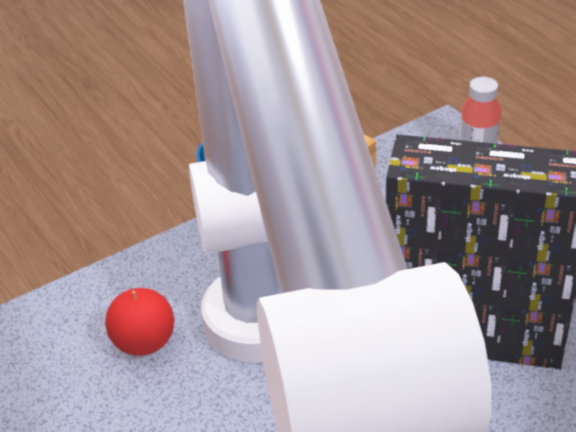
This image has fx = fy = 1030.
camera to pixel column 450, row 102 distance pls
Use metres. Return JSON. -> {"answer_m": 2.867}
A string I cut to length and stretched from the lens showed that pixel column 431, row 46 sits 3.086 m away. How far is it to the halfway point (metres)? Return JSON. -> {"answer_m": 1.543}
